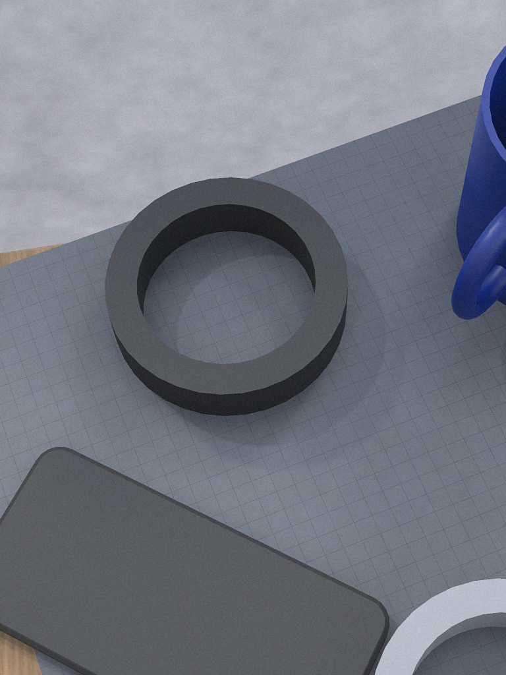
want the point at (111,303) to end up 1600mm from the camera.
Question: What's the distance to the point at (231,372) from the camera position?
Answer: roughly 540mm

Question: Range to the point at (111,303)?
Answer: roughly 556mm

